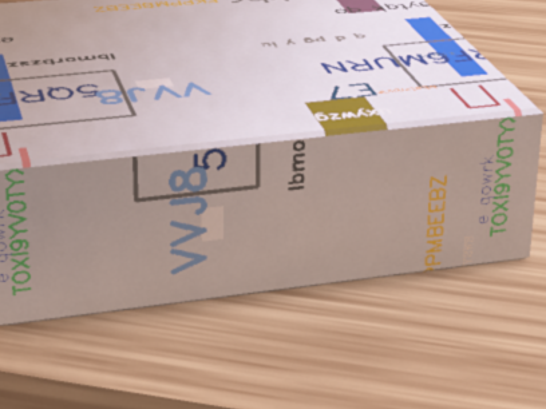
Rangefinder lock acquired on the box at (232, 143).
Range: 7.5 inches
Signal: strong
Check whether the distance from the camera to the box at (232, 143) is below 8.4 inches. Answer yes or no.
yes
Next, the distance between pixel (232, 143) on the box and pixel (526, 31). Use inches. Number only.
4.5
